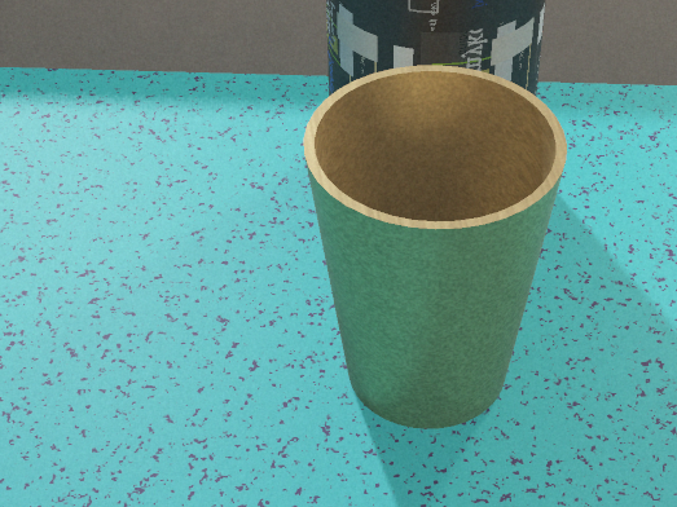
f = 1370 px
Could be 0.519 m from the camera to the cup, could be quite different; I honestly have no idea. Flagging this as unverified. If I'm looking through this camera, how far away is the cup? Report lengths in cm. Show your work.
True size ≈ 6.5 cm
Opposite edges: (316, 213), (534, 274)
Apparent size = √((534 − 316)² + (274 − 213)²) = 226 px
Depth = focal length × true size / apparent size = 1370 × 6.5 / 226 = 39.4 cm
